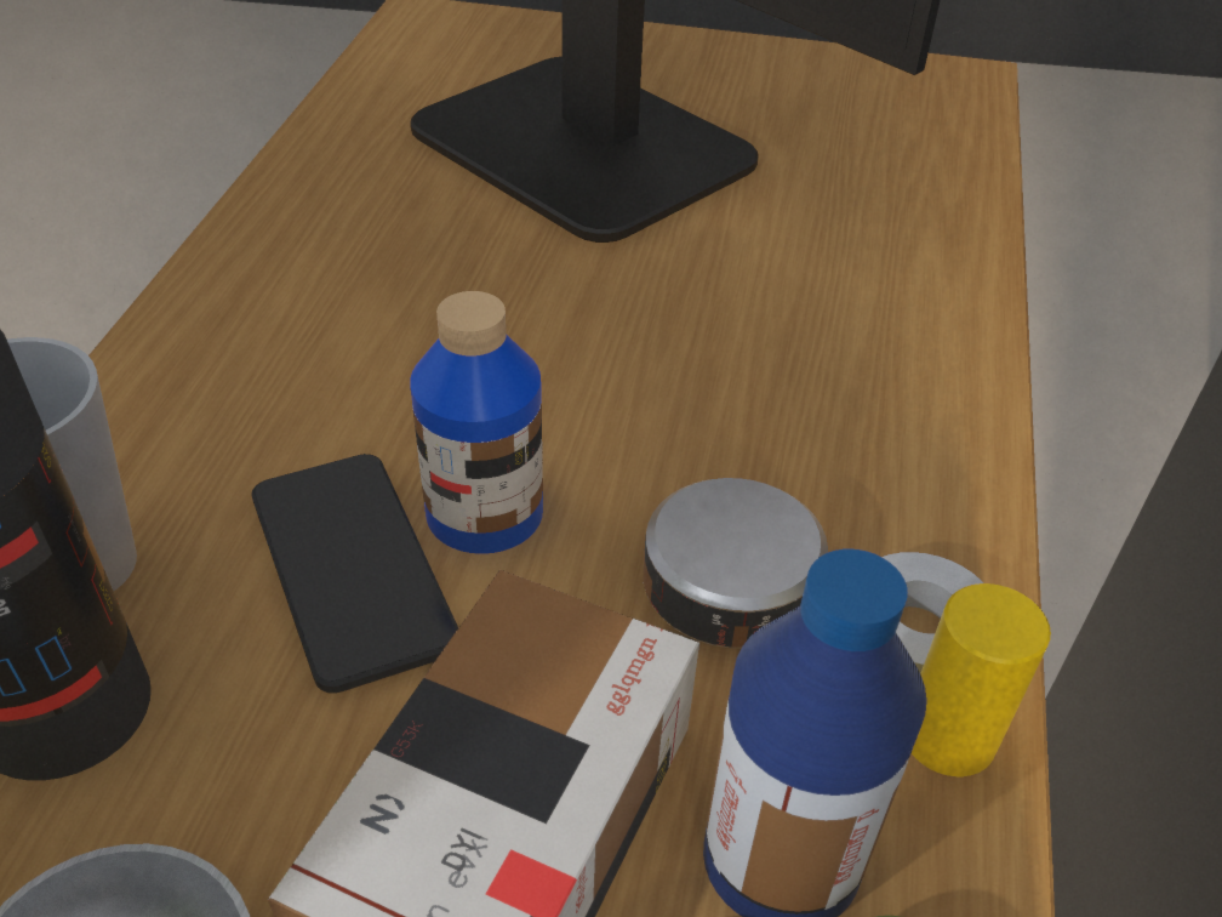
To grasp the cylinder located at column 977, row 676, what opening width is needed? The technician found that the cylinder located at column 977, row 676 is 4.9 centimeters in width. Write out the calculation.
Actual span ≈ 4.9 cm (given)
Answer: 4.9 cm
